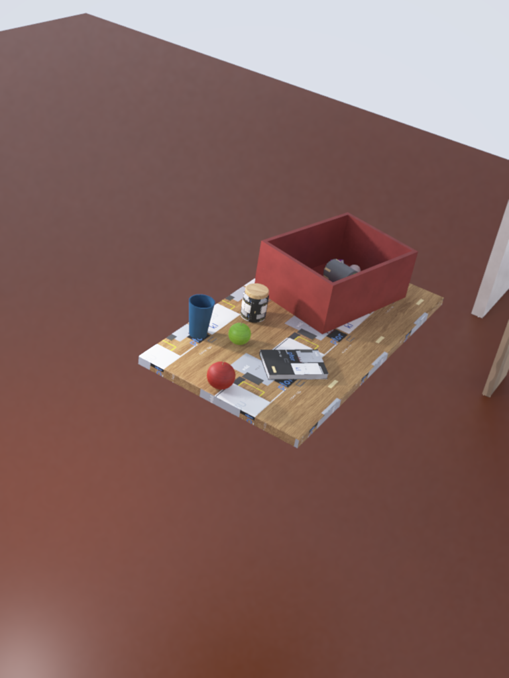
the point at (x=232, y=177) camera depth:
5.56 metres
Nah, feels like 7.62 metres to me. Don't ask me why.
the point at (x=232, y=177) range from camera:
5.56 metres
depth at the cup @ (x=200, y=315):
2.48 metres
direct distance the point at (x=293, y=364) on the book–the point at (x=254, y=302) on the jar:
0.24 metres
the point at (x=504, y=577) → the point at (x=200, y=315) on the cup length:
1.51 metres
